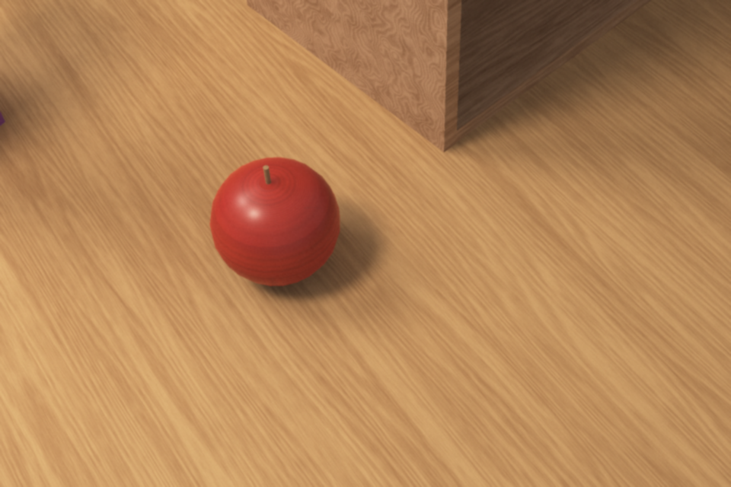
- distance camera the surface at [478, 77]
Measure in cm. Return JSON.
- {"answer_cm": 57.5}
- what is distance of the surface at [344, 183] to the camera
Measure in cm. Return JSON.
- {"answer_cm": 54.4}
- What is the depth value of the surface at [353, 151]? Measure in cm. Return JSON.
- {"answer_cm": 55.7}
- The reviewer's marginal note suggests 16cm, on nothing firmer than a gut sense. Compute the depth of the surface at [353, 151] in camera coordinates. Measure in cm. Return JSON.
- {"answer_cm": 55.7}
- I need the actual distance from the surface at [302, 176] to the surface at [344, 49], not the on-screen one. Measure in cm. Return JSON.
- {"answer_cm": 12.3}
